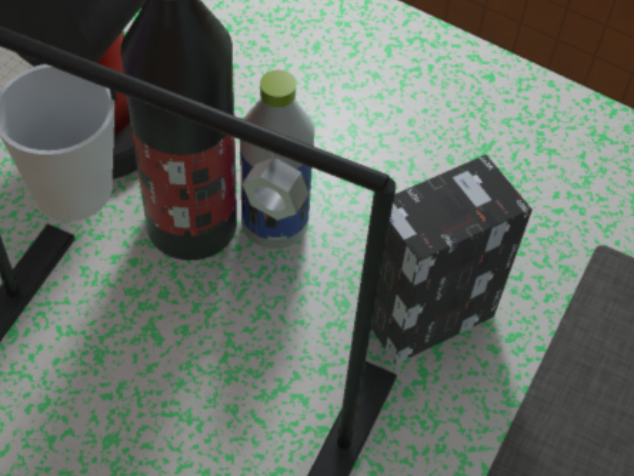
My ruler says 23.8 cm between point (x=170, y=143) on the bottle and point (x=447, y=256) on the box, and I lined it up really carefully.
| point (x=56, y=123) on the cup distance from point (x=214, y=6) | 52.9 cm |
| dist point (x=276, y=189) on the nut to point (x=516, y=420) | 39.7 cm |
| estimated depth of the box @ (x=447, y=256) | 82.7 cm |
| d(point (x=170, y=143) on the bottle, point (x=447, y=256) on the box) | 23.8 cm |
